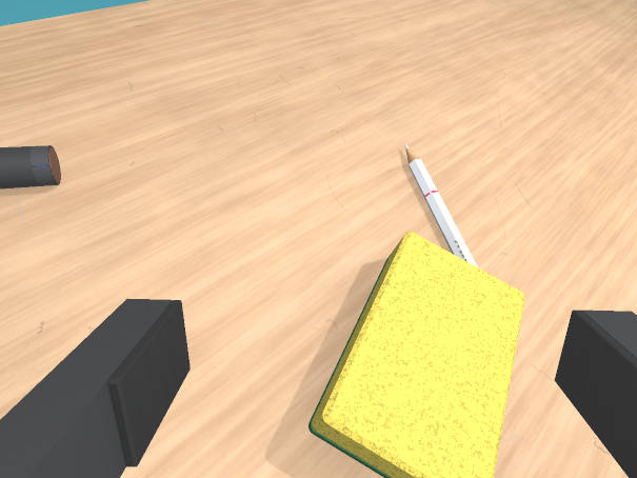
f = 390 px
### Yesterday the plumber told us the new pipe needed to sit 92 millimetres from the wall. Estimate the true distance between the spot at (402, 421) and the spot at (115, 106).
The segment joining the spot at (402, 421) and the spot at (115, 106) has a length of 220 millimetres.

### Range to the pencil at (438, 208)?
The camera depth at the pencil at (438, 208) is 227 millimetres.

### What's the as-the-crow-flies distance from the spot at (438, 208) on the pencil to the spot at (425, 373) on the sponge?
The distance from the spot at (438, 208) on the pencil to the spot at (425, 373) on the sponge is 107 millimetres.

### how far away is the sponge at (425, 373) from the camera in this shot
The camera is separated from the sponge at (425, 373) by 150 millimetres.

